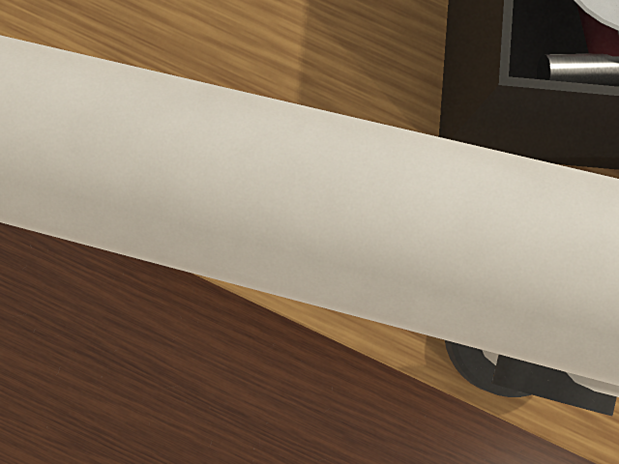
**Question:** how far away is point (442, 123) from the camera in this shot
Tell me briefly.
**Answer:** Depth: 0.739m.

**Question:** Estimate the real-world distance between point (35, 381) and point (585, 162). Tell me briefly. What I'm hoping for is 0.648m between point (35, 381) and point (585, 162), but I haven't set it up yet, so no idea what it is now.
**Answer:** Roughly 1.048m in a straight line.

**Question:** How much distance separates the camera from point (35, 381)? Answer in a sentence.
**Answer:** Its depth is about 1.439m.

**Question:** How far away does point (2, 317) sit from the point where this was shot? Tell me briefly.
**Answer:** Maybe 1.449m.

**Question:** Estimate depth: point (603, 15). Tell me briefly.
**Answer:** Roughly 0.631m from the viewpoint.

